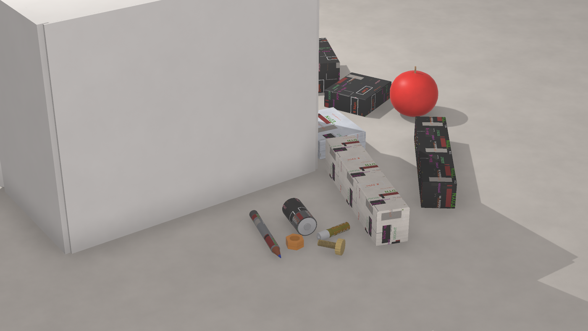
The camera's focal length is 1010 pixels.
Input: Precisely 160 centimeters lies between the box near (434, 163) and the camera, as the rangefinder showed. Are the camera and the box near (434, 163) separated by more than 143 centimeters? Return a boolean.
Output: True
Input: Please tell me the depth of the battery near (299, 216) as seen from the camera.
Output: 148.4 centimeters.
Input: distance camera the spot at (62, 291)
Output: 136.7 centimeters.
